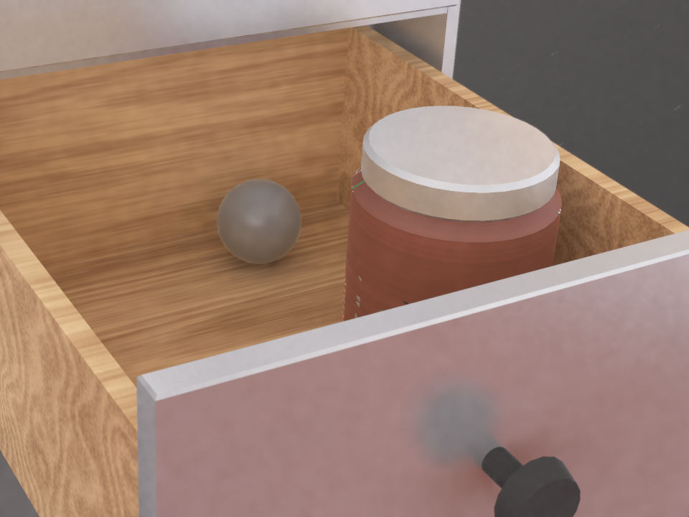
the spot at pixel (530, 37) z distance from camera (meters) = 1.351
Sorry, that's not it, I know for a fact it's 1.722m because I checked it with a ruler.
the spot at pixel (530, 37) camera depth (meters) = 1.722
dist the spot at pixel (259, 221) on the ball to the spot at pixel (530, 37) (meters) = 0.996
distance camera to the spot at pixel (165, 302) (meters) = 0.788
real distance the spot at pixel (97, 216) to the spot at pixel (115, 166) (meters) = 0.033
